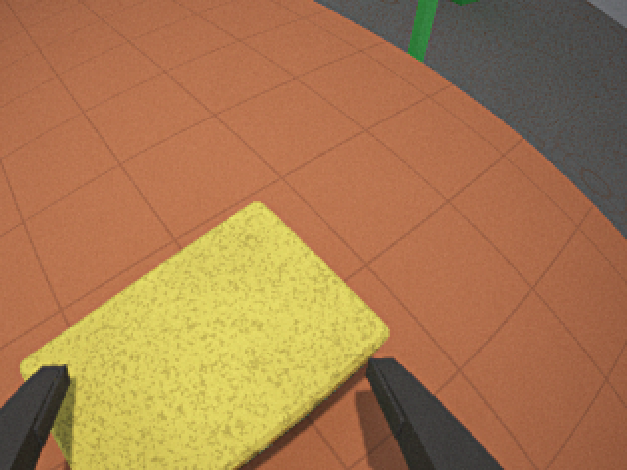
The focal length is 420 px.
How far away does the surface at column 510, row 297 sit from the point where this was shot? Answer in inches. about 7 inches
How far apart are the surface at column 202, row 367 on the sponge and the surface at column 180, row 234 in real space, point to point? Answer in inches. about 3 inches
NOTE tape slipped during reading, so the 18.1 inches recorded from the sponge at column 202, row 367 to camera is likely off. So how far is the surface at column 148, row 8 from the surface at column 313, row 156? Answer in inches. about 8.6 inches
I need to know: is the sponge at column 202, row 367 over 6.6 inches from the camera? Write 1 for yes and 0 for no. 0
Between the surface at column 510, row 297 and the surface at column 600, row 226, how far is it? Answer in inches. about 3.6 inches
